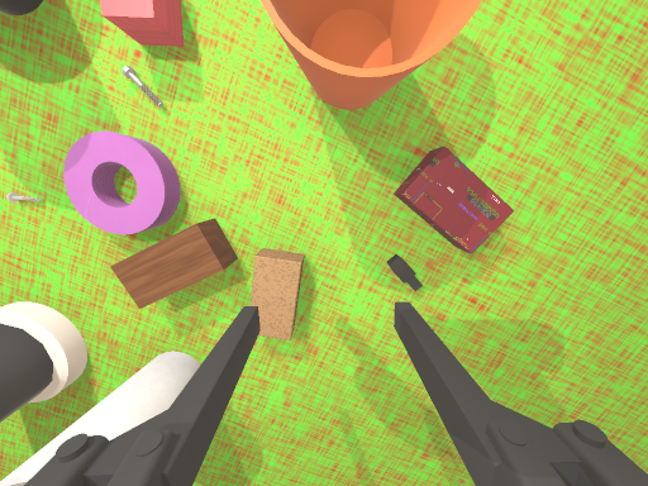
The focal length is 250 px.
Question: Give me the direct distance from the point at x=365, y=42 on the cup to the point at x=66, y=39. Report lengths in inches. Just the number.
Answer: 8.1

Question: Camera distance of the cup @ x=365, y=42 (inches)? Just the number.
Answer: 6.5

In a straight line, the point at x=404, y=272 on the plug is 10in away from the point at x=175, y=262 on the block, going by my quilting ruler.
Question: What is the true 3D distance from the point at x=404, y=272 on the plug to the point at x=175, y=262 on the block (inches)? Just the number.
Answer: 10

